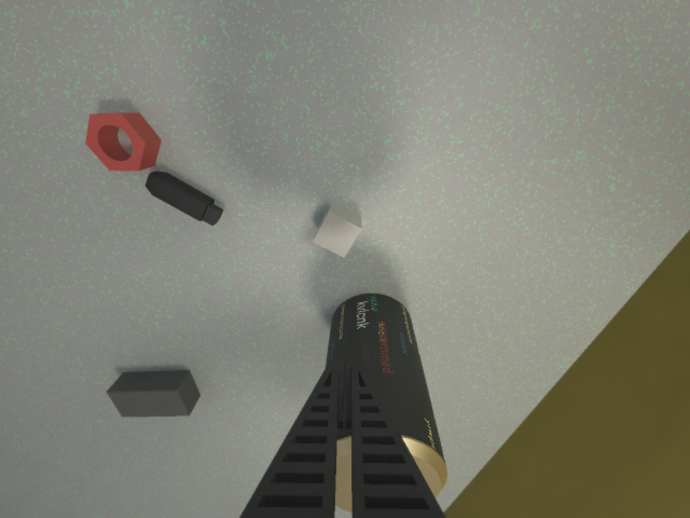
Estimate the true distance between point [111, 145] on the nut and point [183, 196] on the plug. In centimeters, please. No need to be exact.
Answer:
Roughly 5 cm.
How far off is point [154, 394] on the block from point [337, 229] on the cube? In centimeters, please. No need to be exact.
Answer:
Roughly 23 cm.
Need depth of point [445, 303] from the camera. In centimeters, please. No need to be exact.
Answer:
Roughly 24 cm.
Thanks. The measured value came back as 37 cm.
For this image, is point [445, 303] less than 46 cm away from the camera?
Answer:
Yes.
